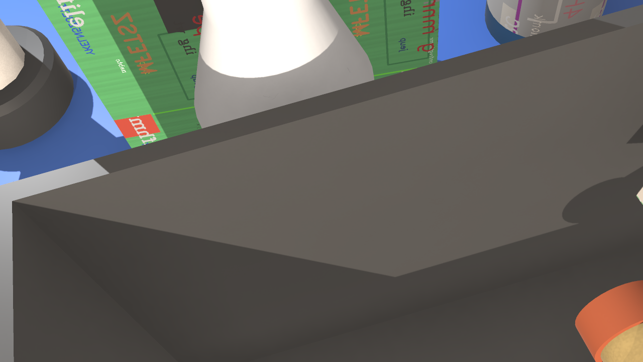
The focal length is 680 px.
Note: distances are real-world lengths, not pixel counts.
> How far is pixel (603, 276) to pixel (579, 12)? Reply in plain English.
Roughly 141mm in a straight line.
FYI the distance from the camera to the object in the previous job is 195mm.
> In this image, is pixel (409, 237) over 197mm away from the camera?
yes
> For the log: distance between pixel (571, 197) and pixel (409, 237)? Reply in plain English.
65mm
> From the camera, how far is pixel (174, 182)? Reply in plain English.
About 183mm from the camera.
